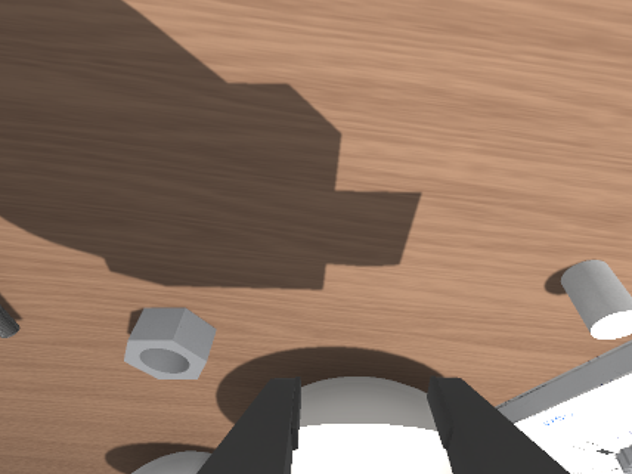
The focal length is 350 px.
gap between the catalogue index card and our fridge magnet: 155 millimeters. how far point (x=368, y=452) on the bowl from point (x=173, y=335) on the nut Around 164 millimeters
